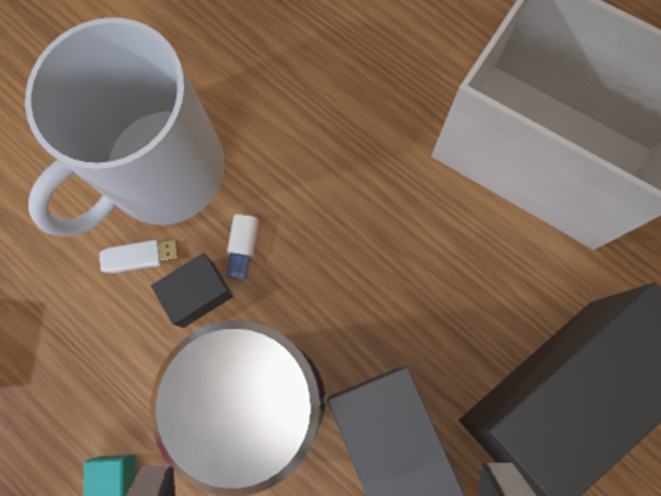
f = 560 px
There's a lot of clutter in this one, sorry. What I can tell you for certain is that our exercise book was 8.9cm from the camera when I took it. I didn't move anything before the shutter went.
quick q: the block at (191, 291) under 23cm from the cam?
No.
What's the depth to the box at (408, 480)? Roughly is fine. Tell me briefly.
That's 26cm.
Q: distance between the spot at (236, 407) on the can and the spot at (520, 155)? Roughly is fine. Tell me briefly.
Around 20cm.
